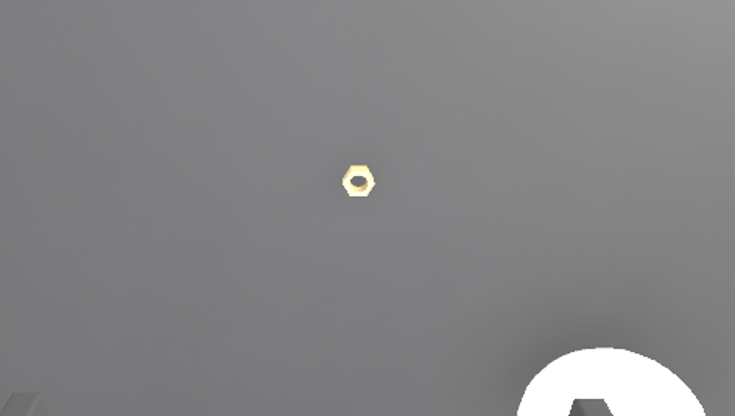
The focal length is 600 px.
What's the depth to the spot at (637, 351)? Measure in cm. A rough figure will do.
Roughly 26 centimeters
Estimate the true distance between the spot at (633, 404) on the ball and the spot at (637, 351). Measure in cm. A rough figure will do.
Roughly 6 centimeters
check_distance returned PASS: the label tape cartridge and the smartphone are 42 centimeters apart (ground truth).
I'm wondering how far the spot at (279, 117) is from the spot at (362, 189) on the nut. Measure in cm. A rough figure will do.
Roughly 4 centimeters
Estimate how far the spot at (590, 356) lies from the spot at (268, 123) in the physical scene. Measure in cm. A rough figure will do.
Roughly 15 centimeters
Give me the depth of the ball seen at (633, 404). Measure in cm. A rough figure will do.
Roughly 21 centimeters
